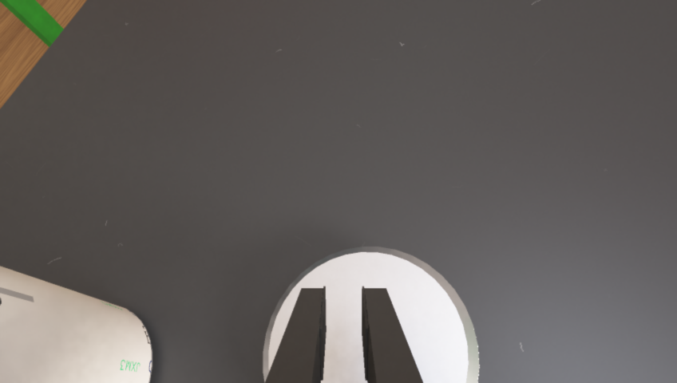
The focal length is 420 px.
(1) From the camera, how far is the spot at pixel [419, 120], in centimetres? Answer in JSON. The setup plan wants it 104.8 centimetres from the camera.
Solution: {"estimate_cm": 24.7}
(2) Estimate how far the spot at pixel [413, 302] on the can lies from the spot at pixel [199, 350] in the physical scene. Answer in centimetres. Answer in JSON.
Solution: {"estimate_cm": 11.6}
